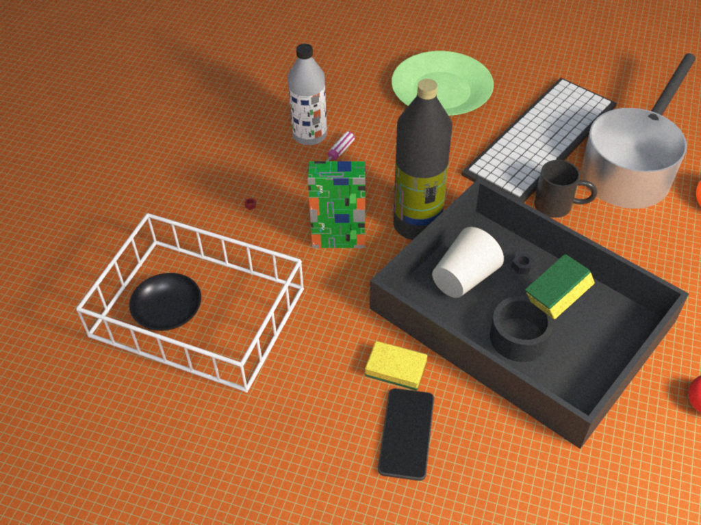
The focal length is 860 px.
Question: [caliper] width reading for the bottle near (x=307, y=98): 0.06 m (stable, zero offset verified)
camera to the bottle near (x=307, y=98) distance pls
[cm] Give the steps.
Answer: Real size = 6.0 cm (as stated)
Endpoints: (289, 95), (324, 92)
Size in the image = √((324 − 289)² + (95 − 92)²) = 35 px
Depth = focal length × real size ÷ size in the image = 860 × 6.0 ÷ 35 = 147.4 cm
